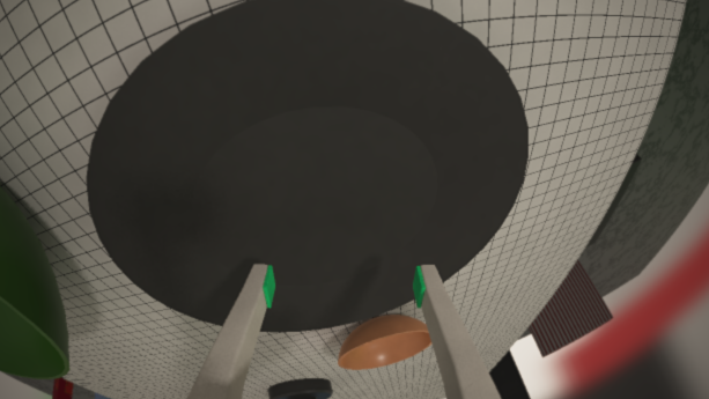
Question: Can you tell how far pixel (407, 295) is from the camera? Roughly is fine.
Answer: In camera coordinates, pixel (407, 295) has a depth of 9 in.

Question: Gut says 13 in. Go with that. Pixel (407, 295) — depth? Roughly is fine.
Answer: The depth at pixel (407, 295) is 9 in.

